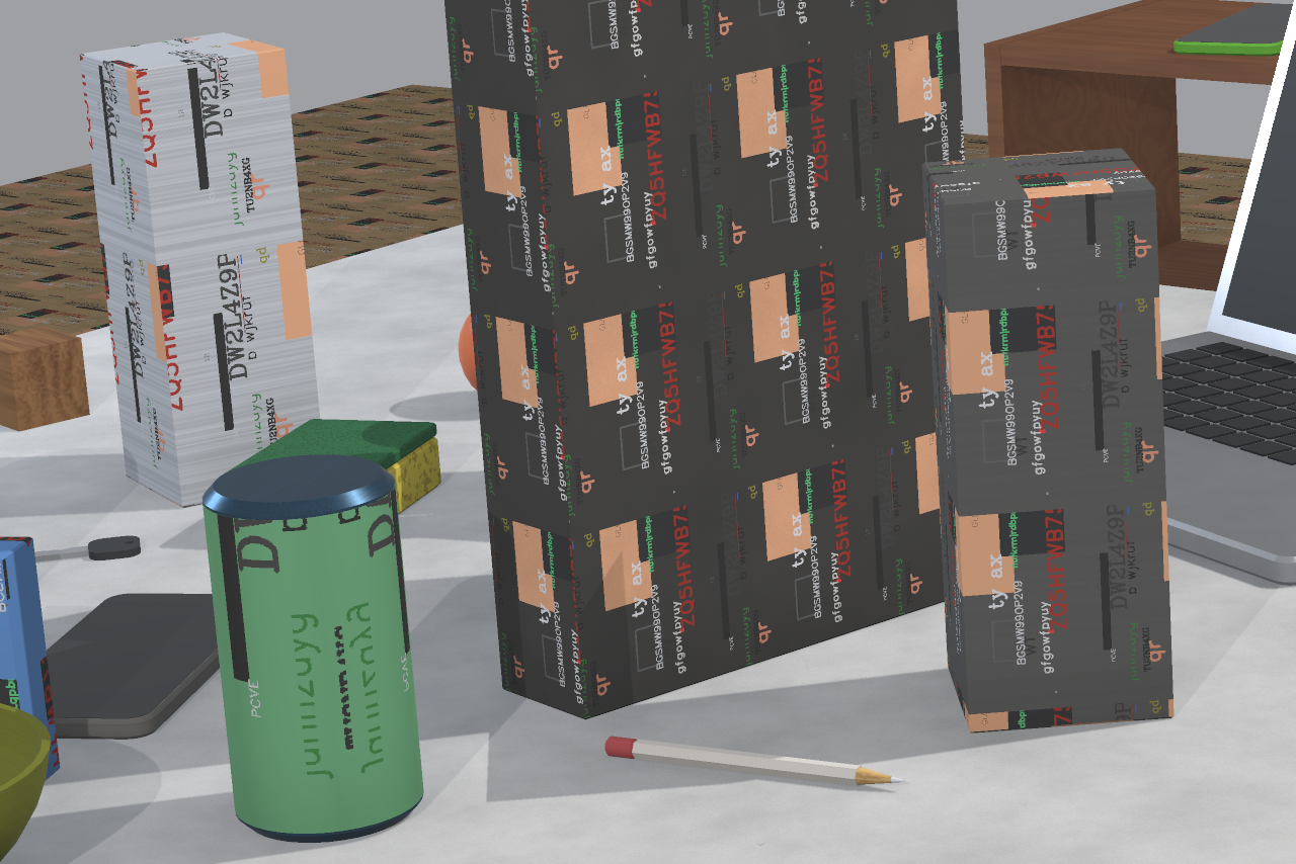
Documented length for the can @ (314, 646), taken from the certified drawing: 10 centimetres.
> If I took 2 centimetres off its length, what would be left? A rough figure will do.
8 centimetres
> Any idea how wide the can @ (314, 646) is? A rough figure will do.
5 centimetres
